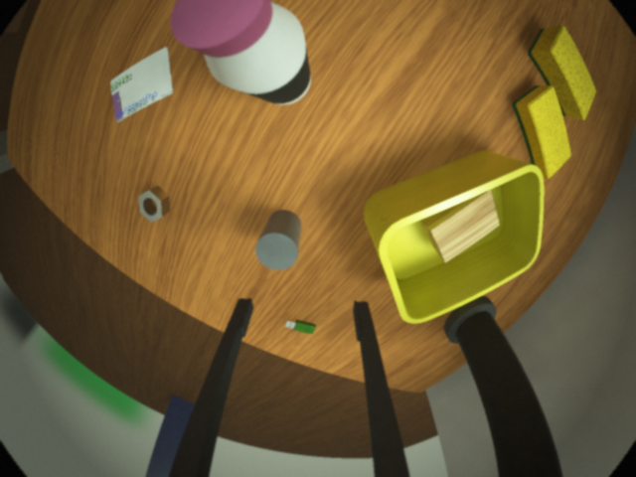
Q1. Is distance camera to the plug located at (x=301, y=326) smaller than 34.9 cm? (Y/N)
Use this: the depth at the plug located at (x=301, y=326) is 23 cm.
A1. Y.

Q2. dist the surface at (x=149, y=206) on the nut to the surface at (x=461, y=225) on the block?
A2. 25.5 cm.

